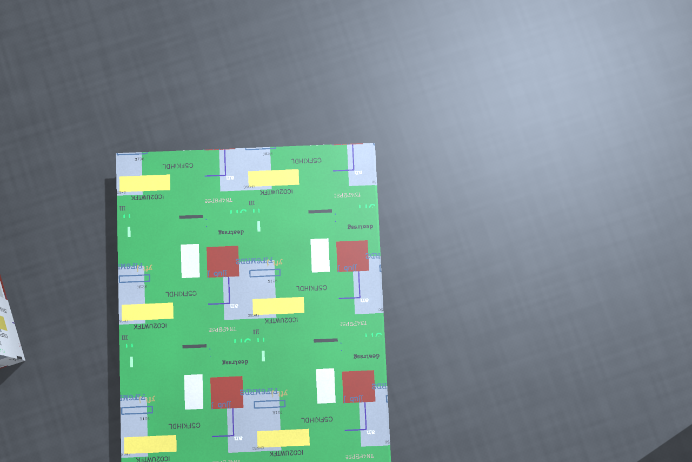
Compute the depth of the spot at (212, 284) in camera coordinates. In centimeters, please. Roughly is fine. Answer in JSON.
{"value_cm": 57}
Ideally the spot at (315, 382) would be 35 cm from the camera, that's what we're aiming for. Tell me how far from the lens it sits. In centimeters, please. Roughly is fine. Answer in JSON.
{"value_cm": 56}
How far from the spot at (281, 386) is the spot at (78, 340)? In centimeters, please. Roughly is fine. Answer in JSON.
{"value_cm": 10}
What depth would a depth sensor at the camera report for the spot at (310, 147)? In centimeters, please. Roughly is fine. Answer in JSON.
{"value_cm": 58}
